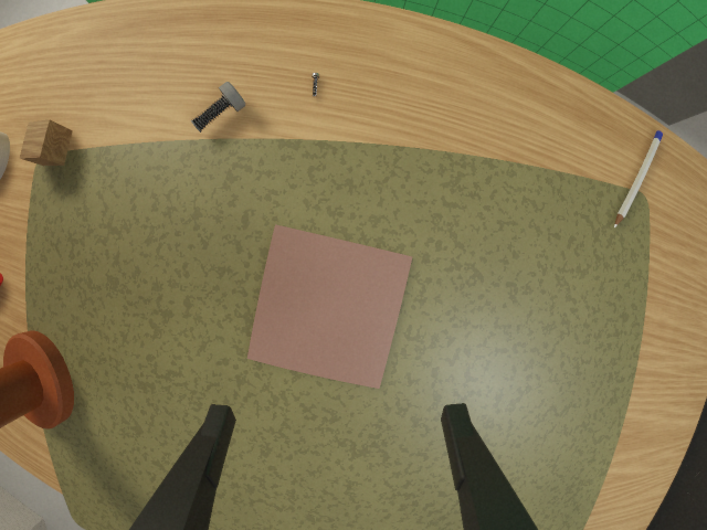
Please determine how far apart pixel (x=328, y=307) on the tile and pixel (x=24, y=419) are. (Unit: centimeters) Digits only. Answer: 34.9
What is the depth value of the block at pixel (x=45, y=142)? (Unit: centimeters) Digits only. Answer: 18.4
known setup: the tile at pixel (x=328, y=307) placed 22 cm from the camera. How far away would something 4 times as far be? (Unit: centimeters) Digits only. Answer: 88
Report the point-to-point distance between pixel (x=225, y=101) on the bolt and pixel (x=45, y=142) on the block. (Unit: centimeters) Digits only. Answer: 15.8
